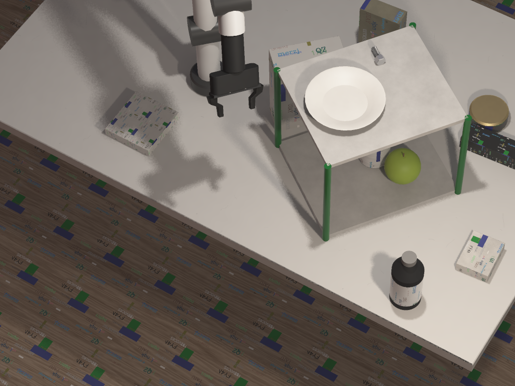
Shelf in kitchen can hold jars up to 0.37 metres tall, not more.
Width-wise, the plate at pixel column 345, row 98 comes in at 0.16 metres.
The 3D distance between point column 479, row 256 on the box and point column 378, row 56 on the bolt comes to 0.46 metres.
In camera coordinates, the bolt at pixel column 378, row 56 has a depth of 3.4 metres.
